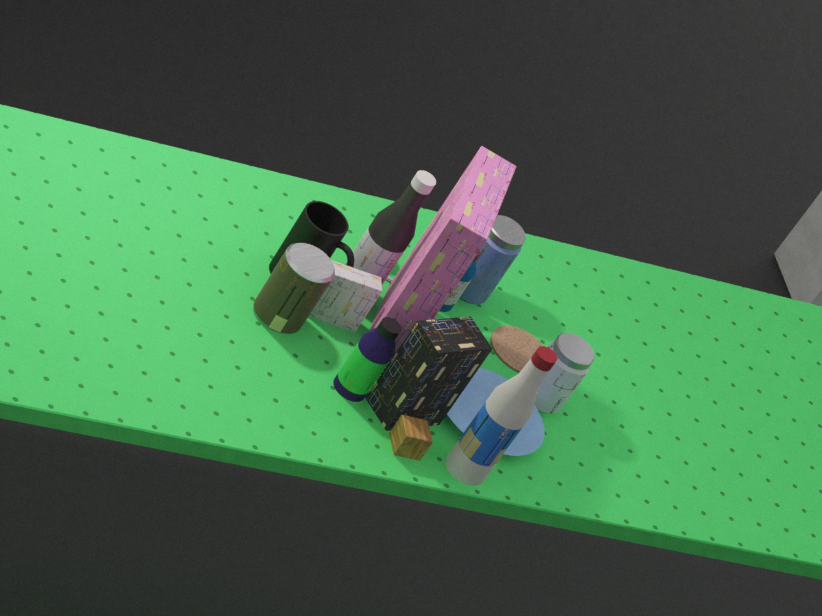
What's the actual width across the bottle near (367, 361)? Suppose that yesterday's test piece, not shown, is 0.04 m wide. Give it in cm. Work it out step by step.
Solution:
Distance from the camera ≈ 416.8 cm
Edge pixels: (354, 348), (384, 368)
Size in pixels = √((384 − 354)² + (368 − 348)²) = 36 px
Focal length ≈ 3120 px
True size = distance from the camera × size in pixels ÷ focal length = 416.8 × 36 ÷ 3120 = 4.8 cm
